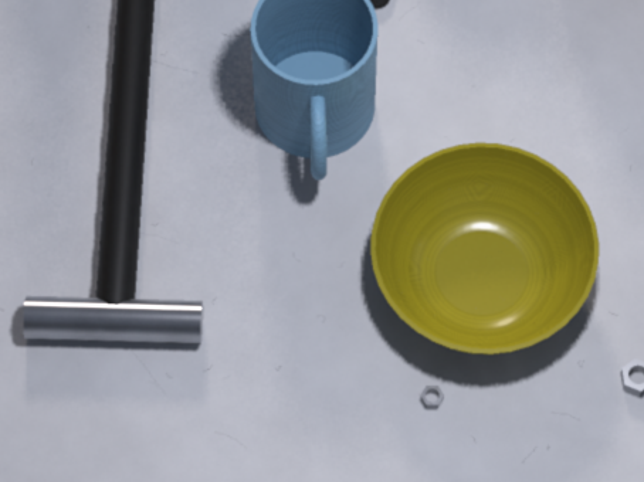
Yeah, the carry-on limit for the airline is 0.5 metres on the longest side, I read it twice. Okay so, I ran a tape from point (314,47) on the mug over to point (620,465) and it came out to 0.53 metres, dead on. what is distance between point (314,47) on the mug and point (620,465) 0.53 metres
